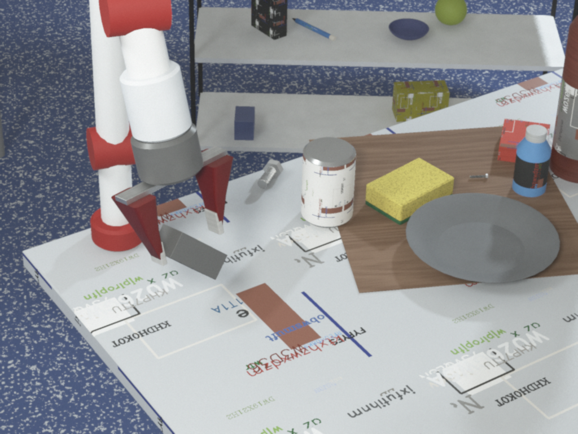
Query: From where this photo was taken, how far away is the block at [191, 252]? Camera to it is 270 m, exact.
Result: That 270 m doesn't fit this picture. I'd estimate 1.57 m.
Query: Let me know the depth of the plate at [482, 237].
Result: Approximately 2.07 m
